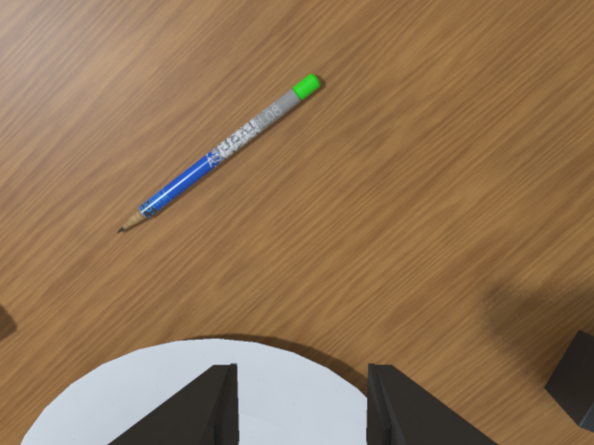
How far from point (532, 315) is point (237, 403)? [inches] 8.5 in
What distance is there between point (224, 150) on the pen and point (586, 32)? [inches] 6.7 in
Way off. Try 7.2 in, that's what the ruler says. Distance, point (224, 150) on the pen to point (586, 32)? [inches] 7.2 in
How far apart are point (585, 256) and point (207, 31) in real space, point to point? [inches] 8.8 in
